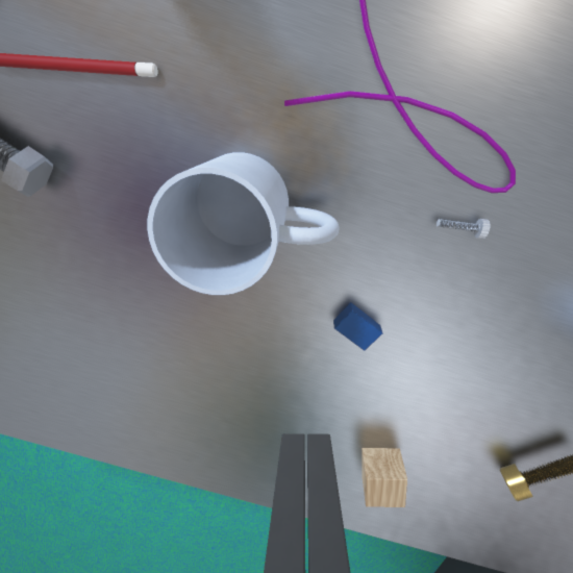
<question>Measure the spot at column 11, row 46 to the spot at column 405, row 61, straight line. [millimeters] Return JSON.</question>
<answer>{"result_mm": 270}</answer>
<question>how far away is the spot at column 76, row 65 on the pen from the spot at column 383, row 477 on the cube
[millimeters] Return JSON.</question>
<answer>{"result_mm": 413}</answer>
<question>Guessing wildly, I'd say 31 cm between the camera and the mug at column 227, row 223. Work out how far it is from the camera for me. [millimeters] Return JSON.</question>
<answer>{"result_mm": 304}</answer>
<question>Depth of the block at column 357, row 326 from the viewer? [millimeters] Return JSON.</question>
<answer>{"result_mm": 319}</answer>
